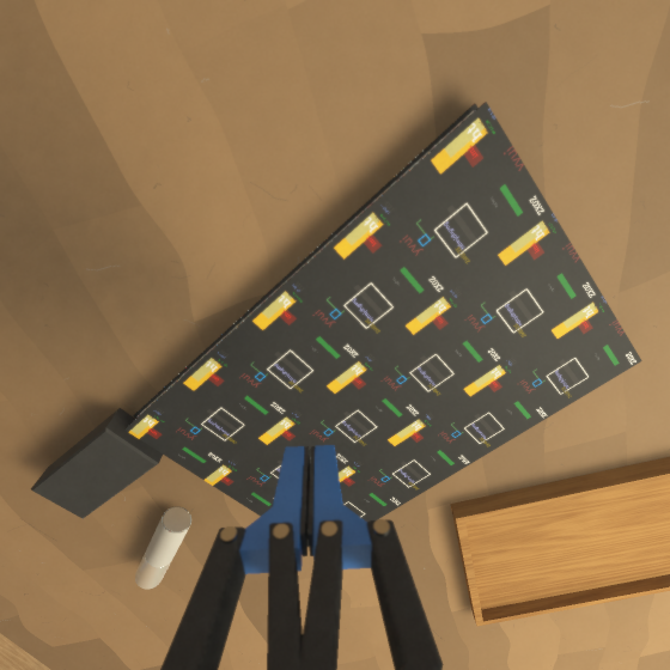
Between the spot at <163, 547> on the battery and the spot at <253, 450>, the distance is 3.8 in.
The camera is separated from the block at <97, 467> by 8.2 in.
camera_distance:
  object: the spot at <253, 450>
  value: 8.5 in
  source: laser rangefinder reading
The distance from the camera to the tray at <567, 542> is 11.1 in.
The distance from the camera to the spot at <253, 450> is 8.5 in.
